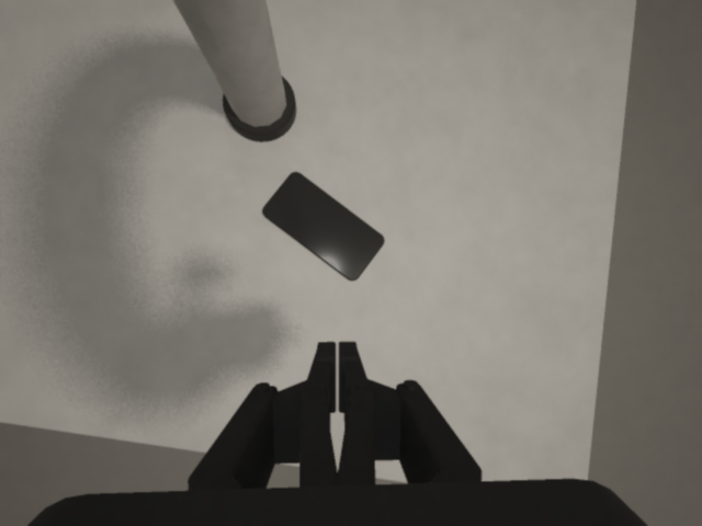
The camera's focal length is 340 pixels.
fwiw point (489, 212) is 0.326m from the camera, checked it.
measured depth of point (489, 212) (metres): 0.326
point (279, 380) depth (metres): 0.298
